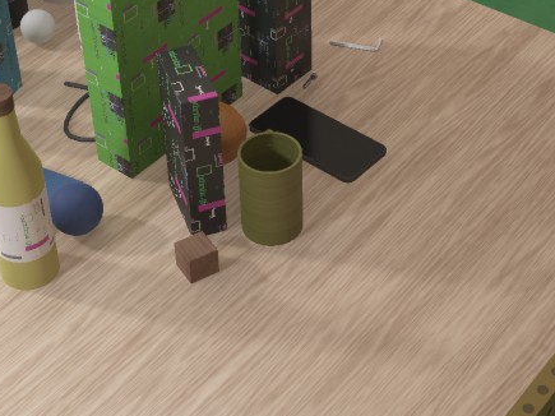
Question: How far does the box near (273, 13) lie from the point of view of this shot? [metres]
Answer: 1.55 m

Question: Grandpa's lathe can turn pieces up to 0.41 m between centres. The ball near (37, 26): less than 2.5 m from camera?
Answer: yep

